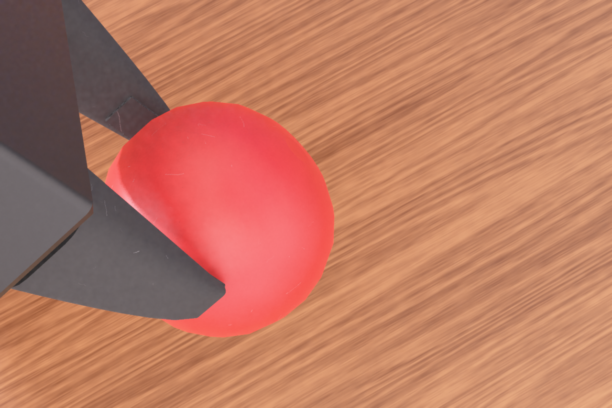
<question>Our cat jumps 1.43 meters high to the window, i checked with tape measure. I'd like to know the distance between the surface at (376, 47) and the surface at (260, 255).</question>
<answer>About 1 meter.</answer>
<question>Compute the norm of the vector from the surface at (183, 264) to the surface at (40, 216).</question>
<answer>About 0.07 meters.</answer>
